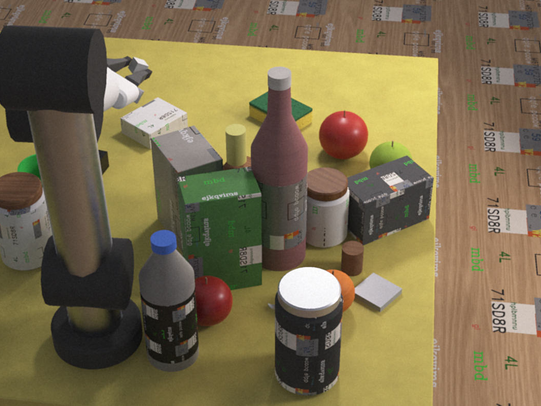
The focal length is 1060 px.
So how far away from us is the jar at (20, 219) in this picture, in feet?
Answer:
4.7 feet
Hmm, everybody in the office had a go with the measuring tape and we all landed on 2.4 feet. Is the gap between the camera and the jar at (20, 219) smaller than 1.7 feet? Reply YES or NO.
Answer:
NO
